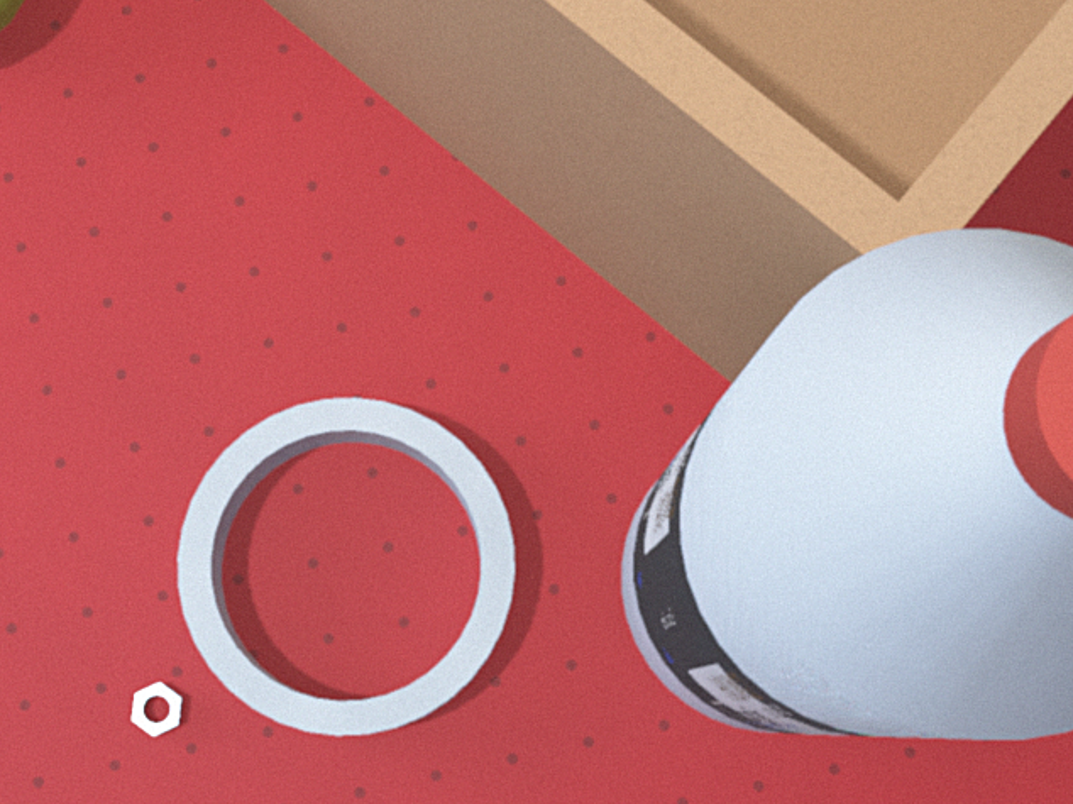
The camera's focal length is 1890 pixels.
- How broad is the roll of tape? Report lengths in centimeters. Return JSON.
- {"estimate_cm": 9.4}
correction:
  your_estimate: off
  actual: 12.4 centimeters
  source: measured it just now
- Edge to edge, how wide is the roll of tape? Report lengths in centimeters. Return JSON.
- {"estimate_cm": 12.4}
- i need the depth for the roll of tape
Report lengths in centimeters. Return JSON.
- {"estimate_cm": 70.5}
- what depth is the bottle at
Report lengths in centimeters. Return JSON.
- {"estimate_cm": 37.5}
